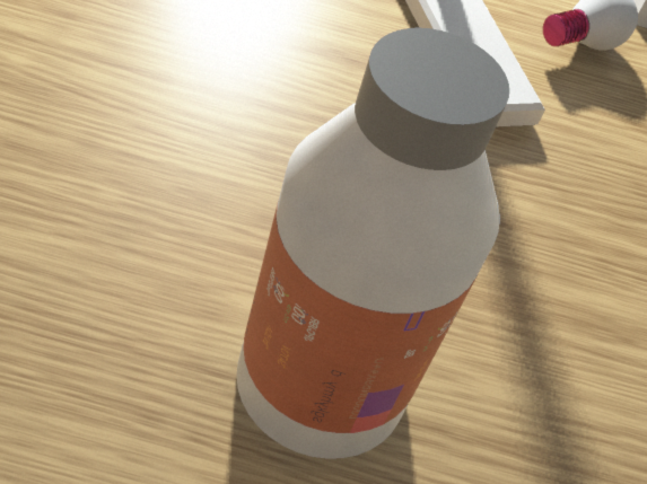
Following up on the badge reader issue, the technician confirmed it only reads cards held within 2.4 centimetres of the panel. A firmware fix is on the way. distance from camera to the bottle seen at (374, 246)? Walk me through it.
Actual span ≈ 4.9 cm
Endpoints: (280, 195), (469, 290)
Span in pixels = sqrt((469 - 280)^2 + (290 - 195)^2) = 212 px
Focal length ≈ 960 px
Distance from the camera = focal length * actual span / span in pixels = 960 * 4.9 / 212 = 22.2 cm
